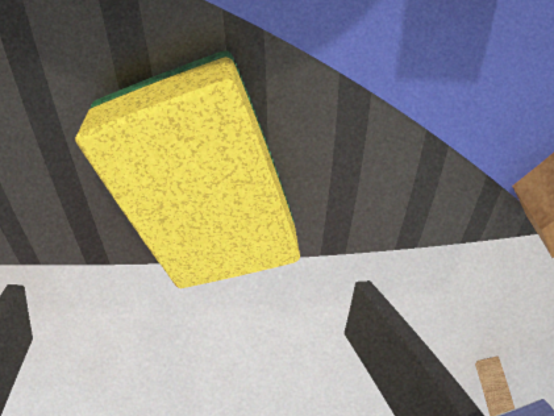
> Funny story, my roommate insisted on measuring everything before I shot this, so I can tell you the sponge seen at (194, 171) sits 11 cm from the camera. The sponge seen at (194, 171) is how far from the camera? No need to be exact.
11 cm.
